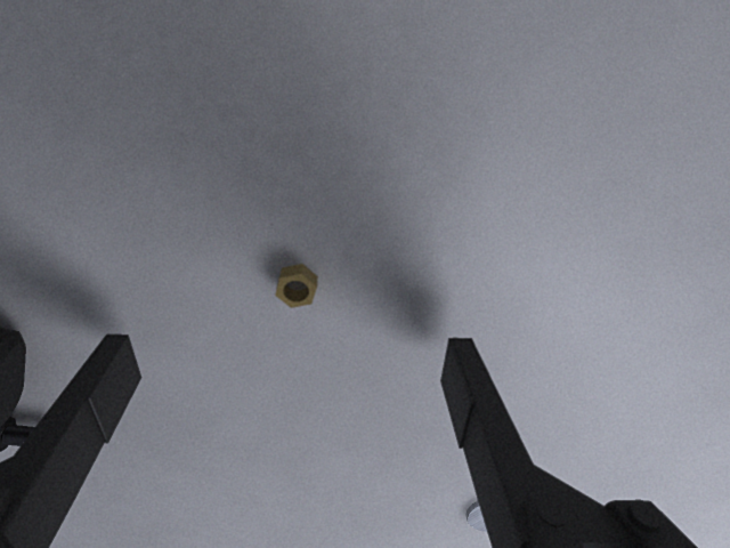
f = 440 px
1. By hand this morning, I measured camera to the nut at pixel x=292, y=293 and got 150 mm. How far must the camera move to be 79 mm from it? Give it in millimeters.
71 mm.
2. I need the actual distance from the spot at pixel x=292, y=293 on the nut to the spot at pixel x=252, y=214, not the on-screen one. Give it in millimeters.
Roughly 32 mm.
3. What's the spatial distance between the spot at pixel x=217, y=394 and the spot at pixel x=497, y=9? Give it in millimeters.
Roughly 165 mm.
